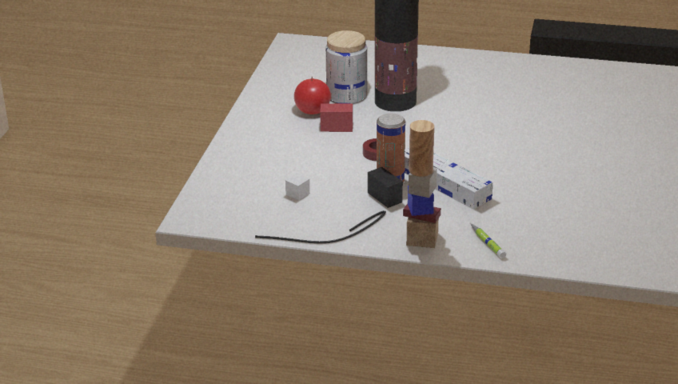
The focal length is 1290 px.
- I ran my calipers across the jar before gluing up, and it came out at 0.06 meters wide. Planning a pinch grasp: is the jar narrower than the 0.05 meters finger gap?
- no
